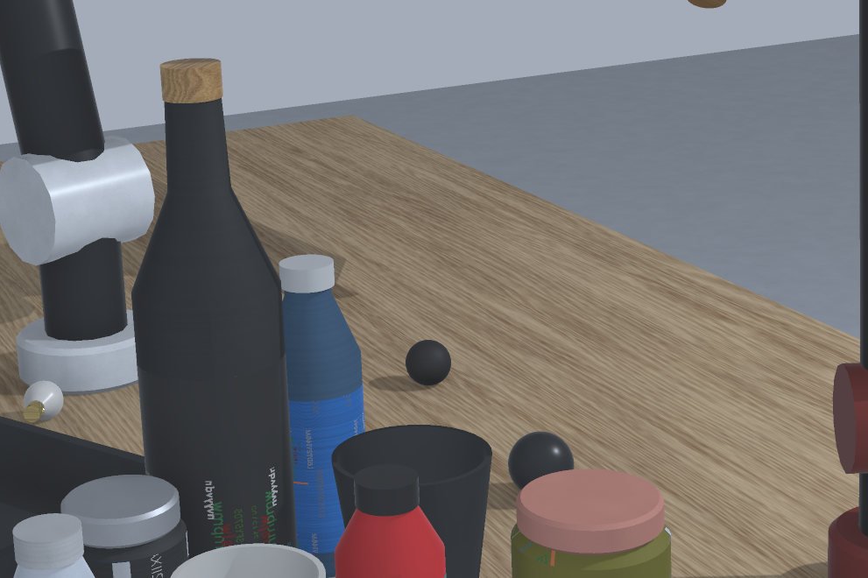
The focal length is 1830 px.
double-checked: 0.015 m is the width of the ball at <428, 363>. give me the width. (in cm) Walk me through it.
Real size = 1.5 cm, as given
So the width is 1.5 cm.
